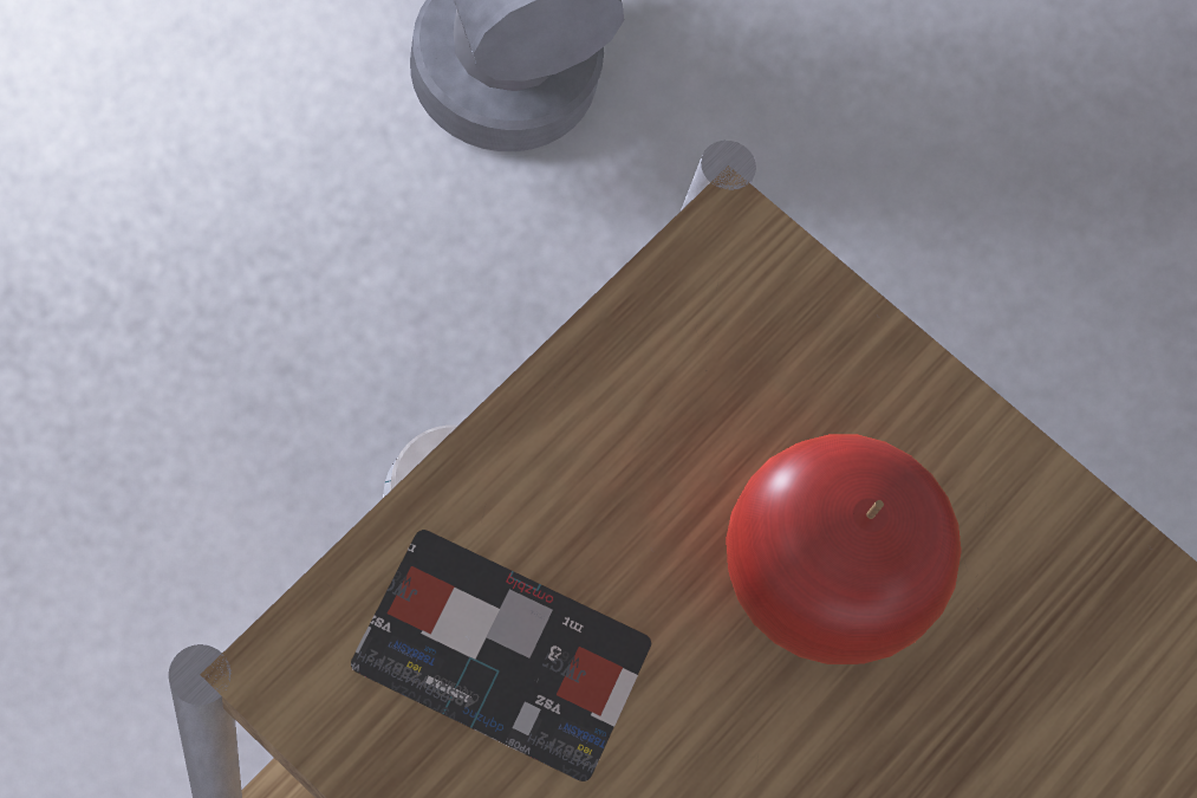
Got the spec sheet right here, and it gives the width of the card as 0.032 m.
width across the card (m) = 0.032
